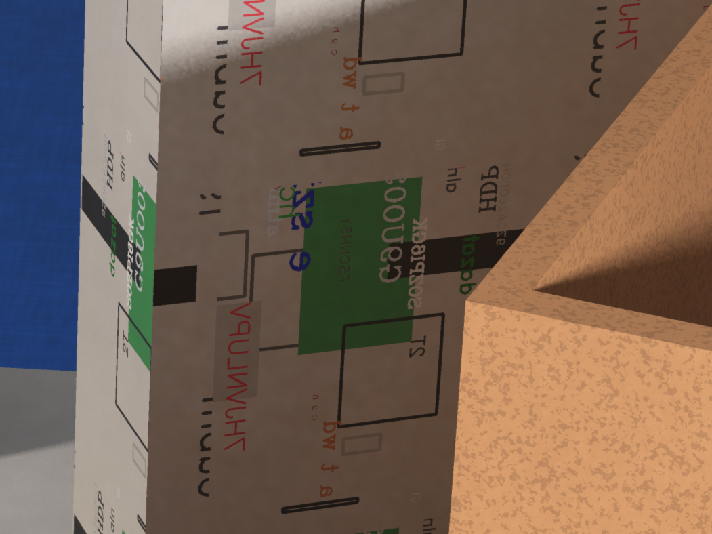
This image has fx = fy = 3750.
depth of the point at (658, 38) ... 90.6 centimeters
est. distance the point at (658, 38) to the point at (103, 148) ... 13.7 centimeters
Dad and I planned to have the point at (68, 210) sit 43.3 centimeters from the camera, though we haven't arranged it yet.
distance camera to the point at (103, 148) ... 91.1 centimeters
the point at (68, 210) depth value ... 284.6 centimeters
